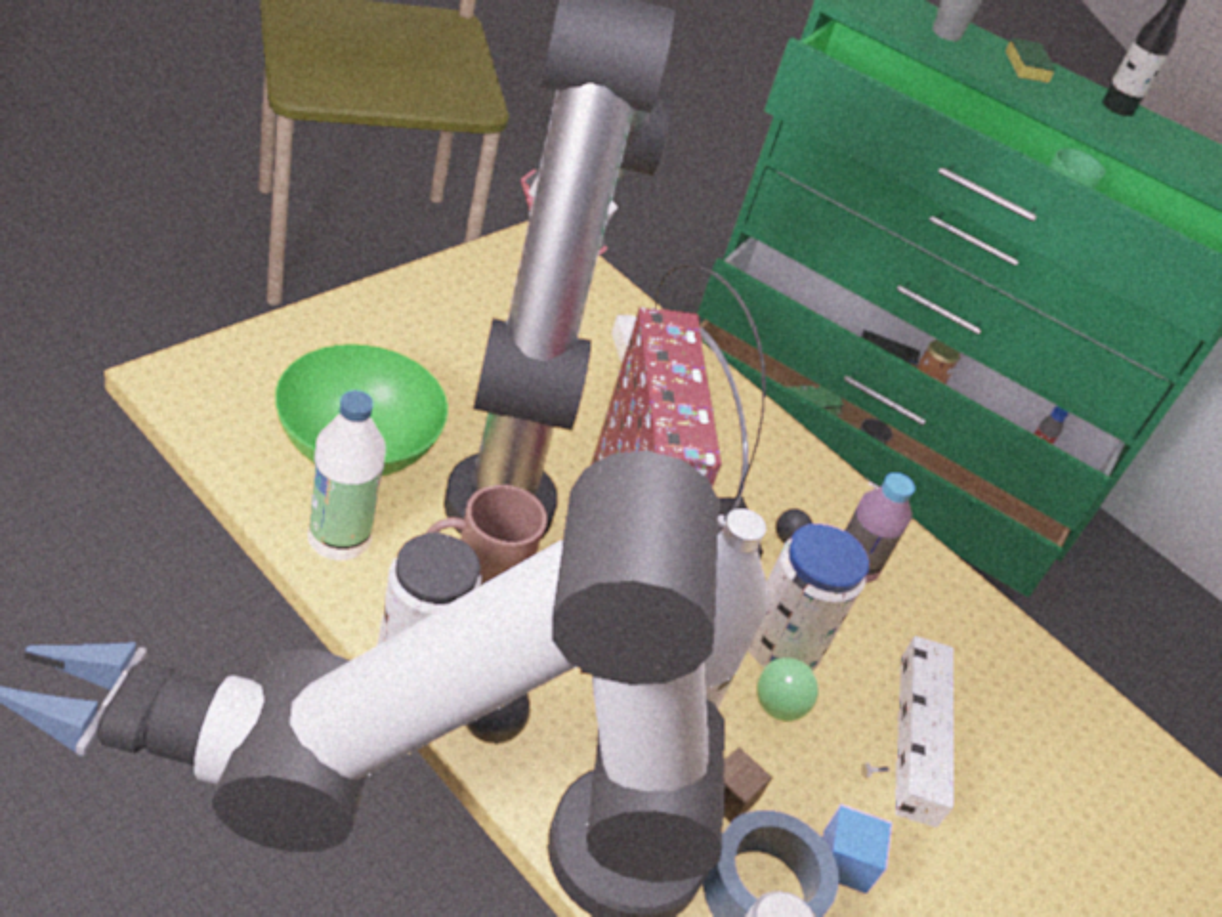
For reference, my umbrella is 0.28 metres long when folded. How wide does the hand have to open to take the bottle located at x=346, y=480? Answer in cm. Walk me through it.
Depth: about 124.5 cm
Opposite edges: (316, 470), (378, 478)
Size in pixels = sqrt((378 - 316)^2 + (478 - 470)^2) = 63 px
Focal length: about 1330 px
Physical size = depth * size in pixels / focal length = 124.5 * 63 / 1330 = 5.9 cm
